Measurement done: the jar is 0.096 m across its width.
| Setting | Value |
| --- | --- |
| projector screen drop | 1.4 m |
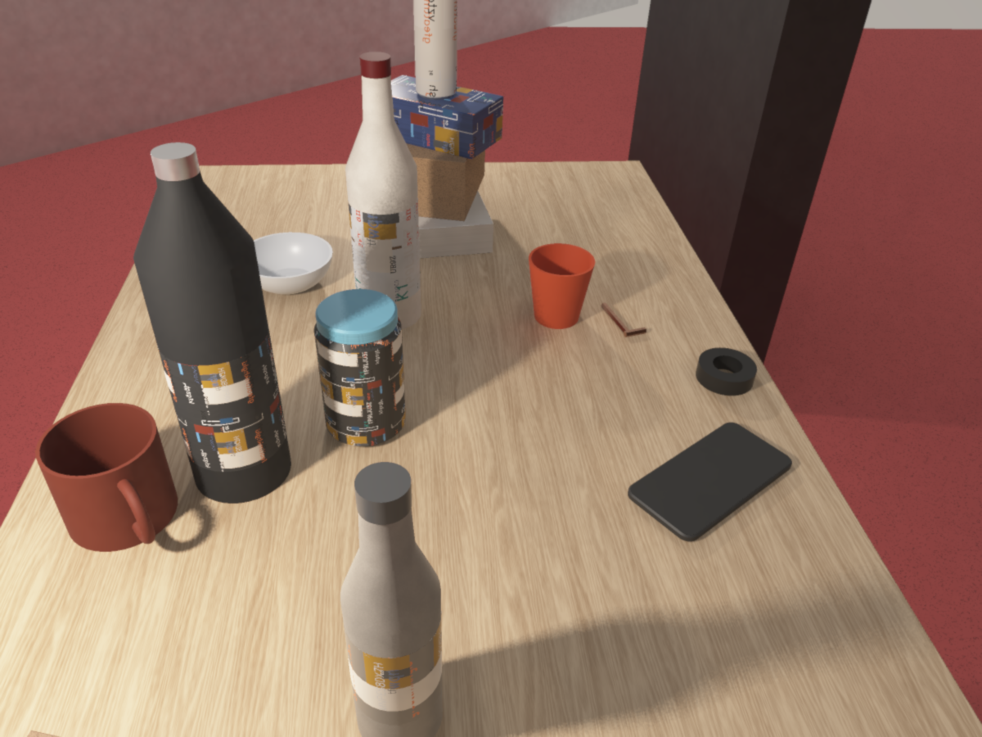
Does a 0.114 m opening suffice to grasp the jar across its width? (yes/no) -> Yes
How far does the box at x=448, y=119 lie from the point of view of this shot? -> 1.262 m
